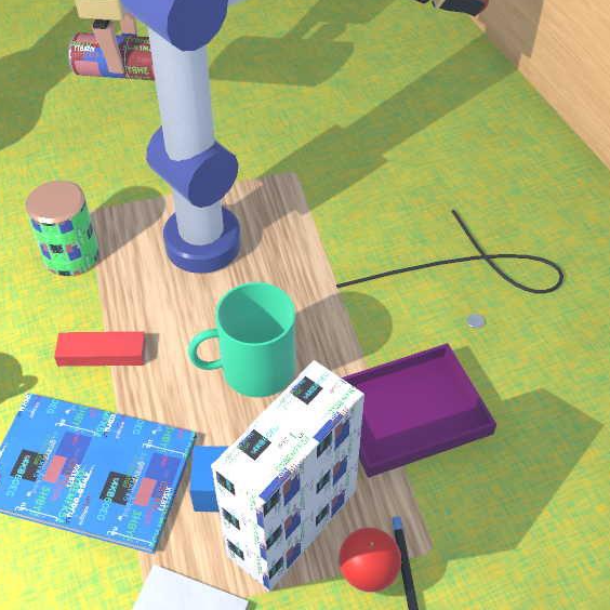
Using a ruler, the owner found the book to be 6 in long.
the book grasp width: 4 in
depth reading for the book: 29 in
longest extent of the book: 6 in
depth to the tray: 30 in
